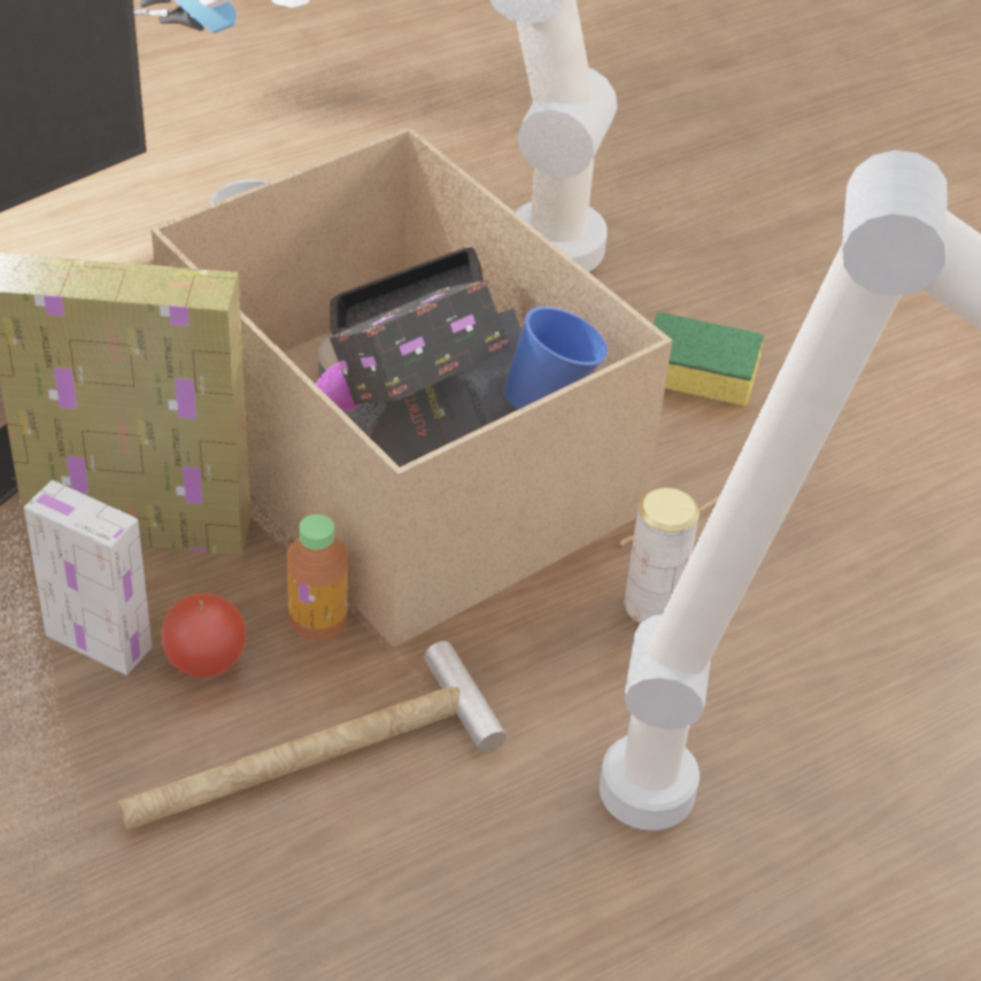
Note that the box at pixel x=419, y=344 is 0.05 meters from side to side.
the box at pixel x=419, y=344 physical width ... 0.05 meters
